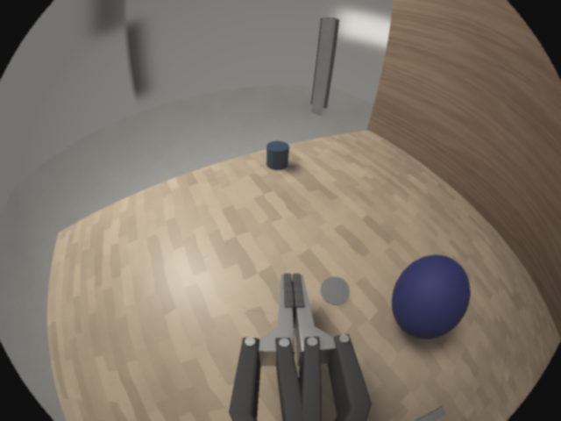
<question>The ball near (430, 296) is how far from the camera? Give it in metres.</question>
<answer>Roughly 0.084 m from the viewpoint.</answer>
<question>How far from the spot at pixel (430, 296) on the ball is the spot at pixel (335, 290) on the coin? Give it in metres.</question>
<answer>Around 0.077 m, point to point.</answer>
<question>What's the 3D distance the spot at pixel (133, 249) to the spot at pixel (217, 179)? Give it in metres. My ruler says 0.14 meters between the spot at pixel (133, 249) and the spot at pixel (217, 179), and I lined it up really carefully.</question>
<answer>Using the given value, 0.14 m.</answer>
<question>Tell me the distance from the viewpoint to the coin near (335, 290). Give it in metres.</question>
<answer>0.149 m.</answer>
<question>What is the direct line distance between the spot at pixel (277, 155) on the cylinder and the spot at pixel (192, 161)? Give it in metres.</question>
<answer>It comes to 1.538 m.</answer>
